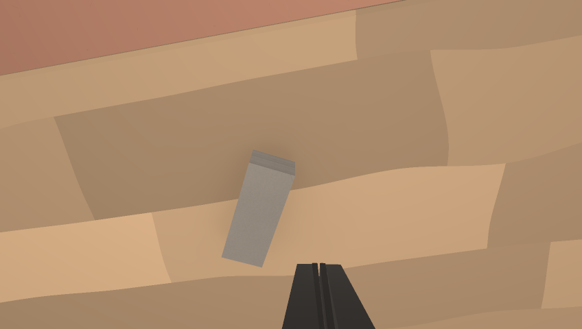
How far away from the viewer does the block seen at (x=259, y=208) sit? 13.9 cm
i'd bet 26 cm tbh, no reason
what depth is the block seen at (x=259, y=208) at 13.9 cm
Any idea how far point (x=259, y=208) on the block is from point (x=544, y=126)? 12.4 cm
